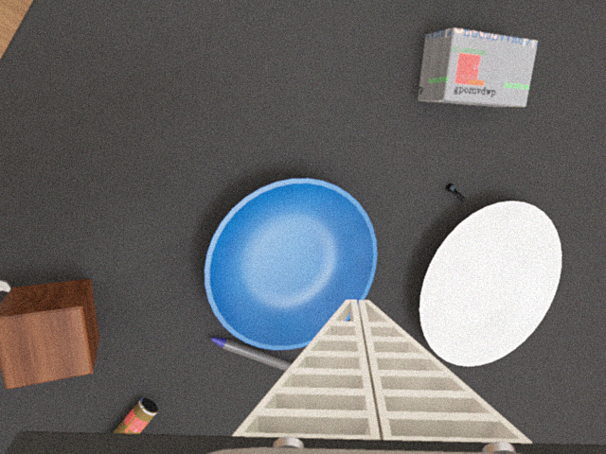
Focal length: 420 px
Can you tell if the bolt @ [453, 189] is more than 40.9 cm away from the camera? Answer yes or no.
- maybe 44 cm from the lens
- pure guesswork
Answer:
no
